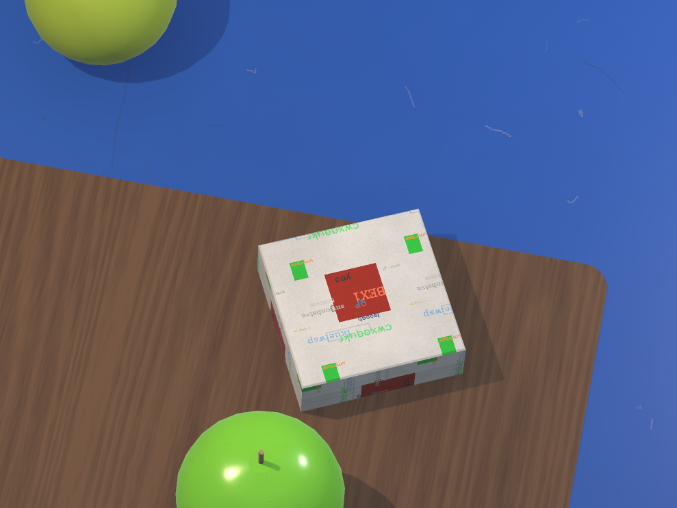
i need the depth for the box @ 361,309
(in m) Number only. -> 1.7
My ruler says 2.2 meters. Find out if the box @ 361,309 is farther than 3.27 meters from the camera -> nope
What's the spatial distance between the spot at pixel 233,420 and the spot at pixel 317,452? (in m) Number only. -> 0.05
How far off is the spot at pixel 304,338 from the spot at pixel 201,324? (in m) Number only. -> 0.08
